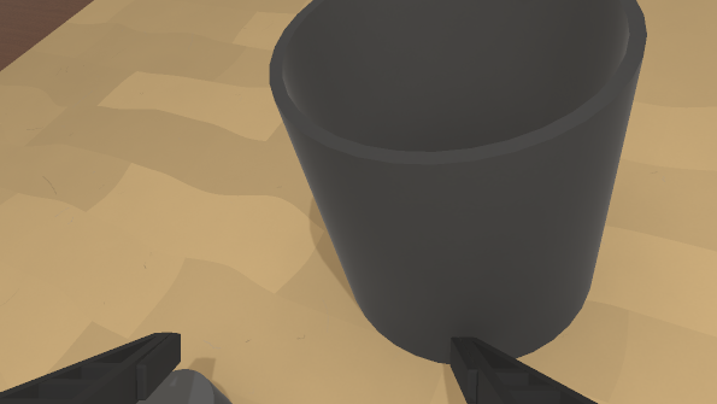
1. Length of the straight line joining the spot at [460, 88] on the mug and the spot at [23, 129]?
9 in
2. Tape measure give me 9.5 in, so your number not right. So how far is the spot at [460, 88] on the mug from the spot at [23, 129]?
9.5 in
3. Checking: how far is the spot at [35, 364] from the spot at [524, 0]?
7.8 in
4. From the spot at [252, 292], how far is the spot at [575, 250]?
4.4 in
